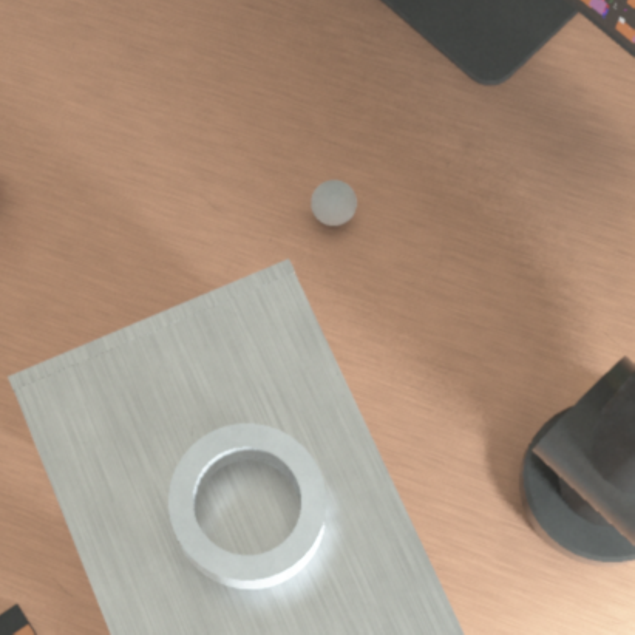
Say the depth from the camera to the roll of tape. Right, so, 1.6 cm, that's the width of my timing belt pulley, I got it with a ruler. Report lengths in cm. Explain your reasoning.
Physical span ≈ 10.9 cm
Edges: (169, 505), (325, 505)
Span in the image = 325 - 169 = 156 px
Focal length ≈ 1620 px
Depth = focal length × physical span / span in the image = 1620 × 10.9 / 156 = 113.2 cm
